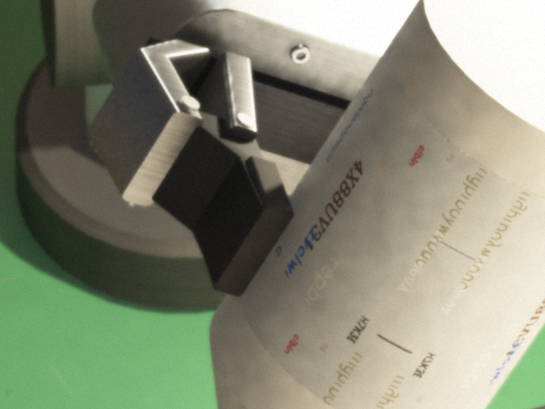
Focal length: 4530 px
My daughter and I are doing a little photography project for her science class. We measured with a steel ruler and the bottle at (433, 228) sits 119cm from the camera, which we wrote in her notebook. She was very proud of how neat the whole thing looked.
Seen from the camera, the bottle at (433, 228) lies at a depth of 119cm.
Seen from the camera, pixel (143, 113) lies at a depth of 124.3cm.
